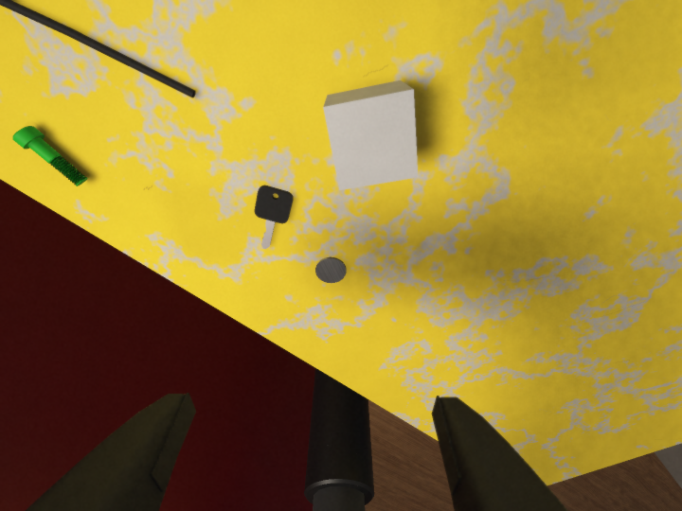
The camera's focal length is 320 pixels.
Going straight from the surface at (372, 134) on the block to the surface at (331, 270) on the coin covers 111 mm.
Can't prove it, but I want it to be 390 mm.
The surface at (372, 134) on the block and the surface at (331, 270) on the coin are 111 mm apart.
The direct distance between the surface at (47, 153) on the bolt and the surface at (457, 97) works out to 227 mm.
